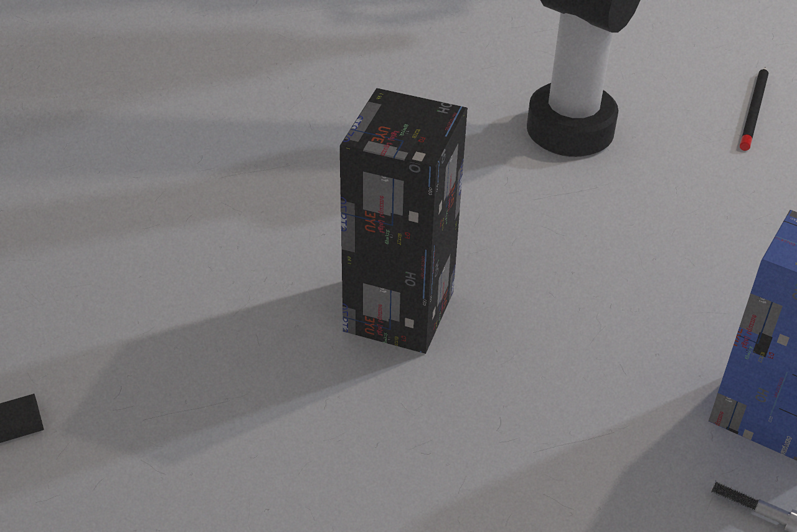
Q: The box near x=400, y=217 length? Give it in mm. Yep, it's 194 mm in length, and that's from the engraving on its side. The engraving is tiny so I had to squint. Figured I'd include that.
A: 194 mm
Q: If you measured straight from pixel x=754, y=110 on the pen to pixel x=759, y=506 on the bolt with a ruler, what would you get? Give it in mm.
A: 470 mm
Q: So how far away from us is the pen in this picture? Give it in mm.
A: 1094 mm
